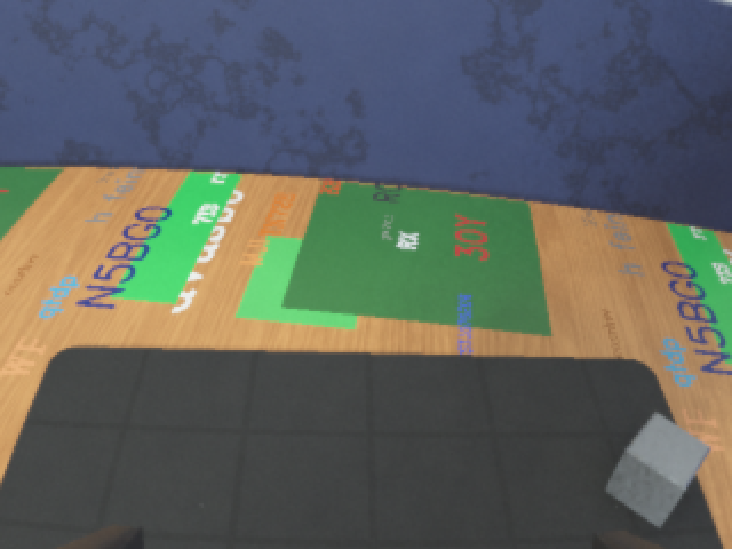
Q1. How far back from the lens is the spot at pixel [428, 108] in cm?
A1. Roughly 50.6 cm

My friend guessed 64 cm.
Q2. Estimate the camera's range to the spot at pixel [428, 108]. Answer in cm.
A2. Roughly 50.6 cm

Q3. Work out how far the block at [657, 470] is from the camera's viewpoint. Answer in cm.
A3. Roughly 22.6 cm

